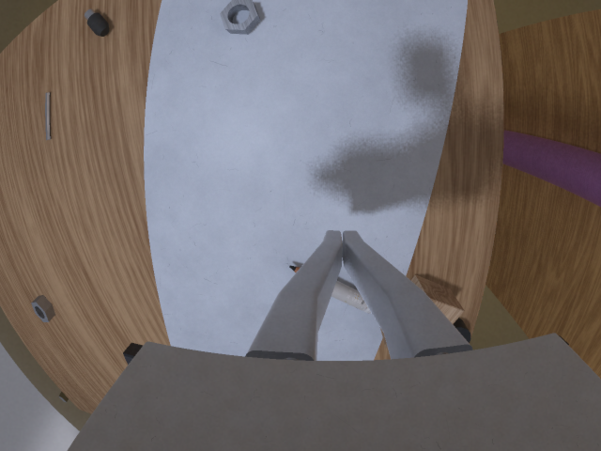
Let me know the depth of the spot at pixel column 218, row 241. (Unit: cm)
24.8

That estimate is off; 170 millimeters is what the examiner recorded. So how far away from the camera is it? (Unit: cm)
17

